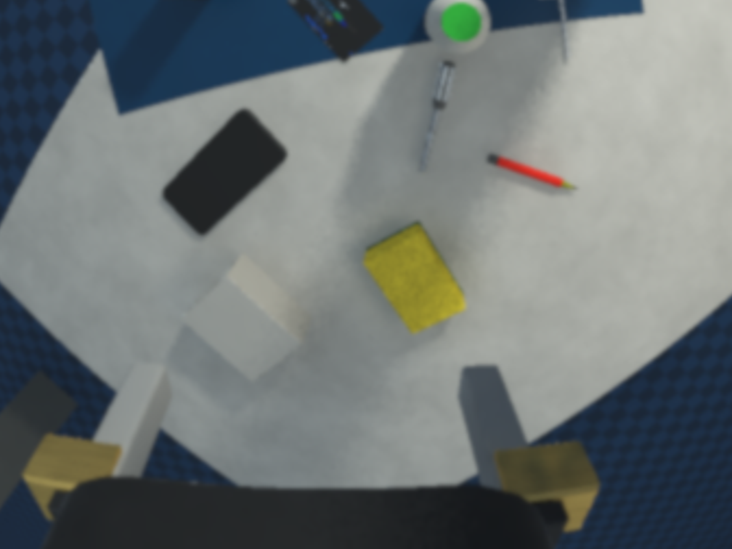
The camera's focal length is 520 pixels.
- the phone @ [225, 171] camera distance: 53.9 cm
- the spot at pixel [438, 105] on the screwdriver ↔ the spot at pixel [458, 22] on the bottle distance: 13.5 cm
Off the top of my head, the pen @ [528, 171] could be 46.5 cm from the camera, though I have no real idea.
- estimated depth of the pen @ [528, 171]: 50.5 cm
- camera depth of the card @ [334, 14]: 45.9 cm
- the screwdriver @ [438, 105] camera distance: 48 cm
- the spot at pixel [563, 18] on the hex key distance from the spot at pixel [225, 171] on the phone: 38.2 cm
